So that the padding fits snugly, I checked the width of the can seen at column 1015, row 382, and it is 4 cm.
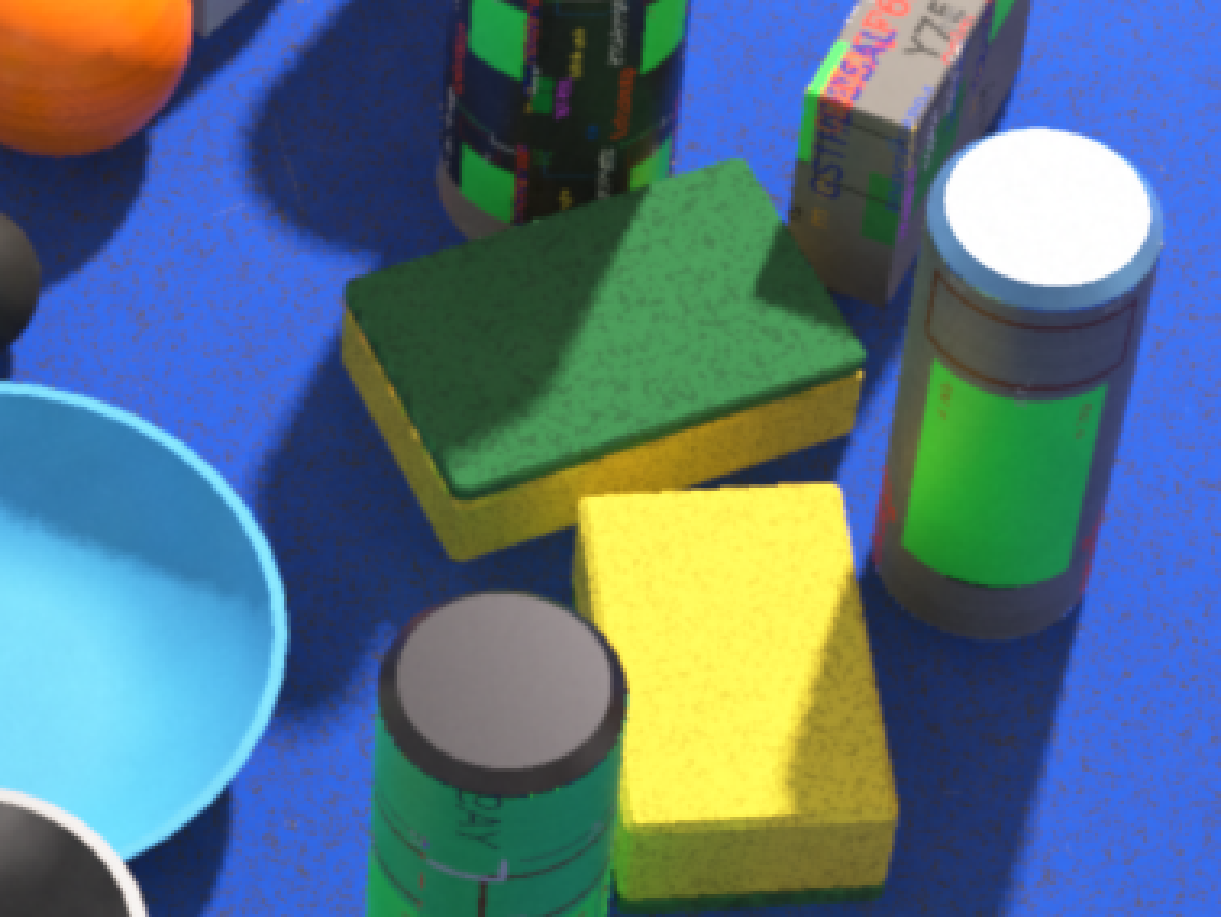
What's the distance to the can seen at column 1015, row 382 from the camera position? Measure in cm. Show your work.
Real span = 4.0 cm (your figure)
Edge pixels: (902, 363), (1127, 408)
Apparent span = sqrt((1127 - 902)^2 + (408 - 363)^2) = 229 px
Focal length: about 5540 px
Distance from the camera = focal length * real span / apparent span = 5540 * 4.0 / 229 = 96.8 cm
